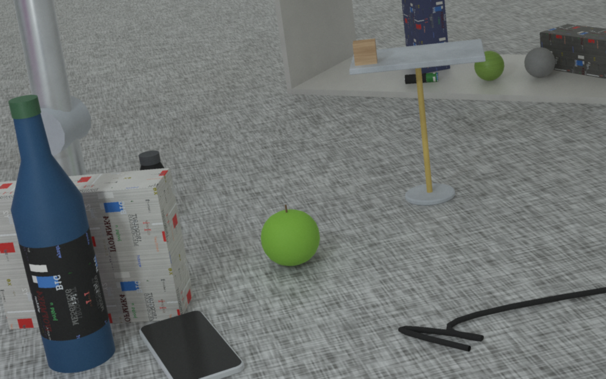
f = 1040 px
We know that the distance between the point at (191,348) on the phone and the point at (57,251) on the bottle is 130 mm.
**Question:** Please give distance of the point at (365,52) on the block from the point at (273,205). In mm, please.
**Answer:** about 206 mm

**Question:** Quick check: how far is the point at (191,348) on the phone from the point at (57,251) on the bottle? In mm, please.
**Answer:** 130 mm

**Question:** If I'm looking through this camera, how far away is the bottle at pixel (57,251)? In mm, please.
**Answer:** about 789 mm

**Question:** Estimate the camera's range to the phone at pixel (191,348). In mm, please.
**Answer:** about 823 mm

